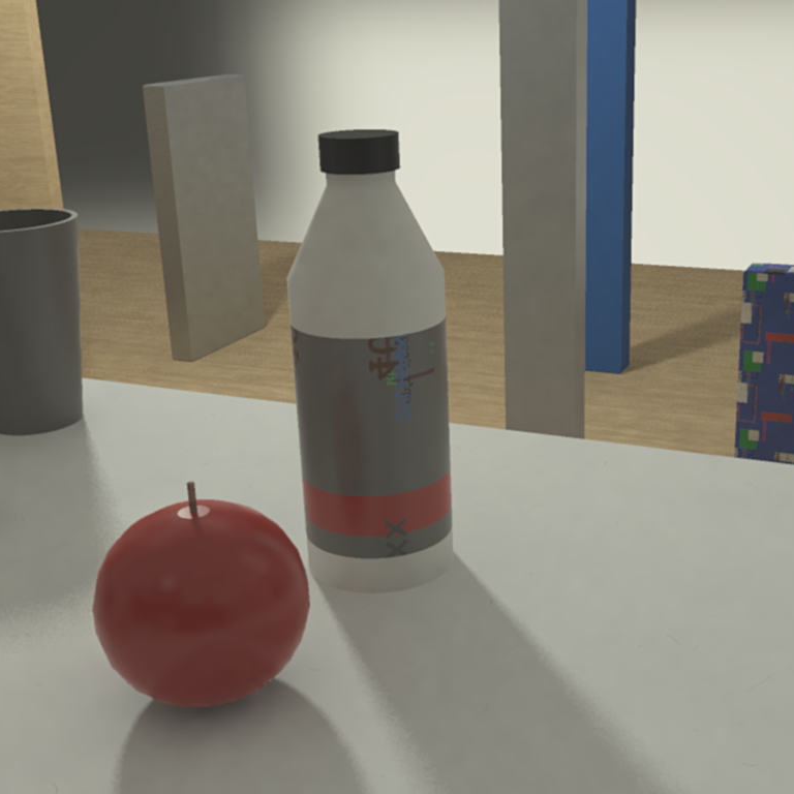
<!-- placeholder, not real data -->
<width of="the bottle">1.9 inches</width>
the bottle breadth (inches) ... 2.3
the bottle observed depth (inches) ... 17.4
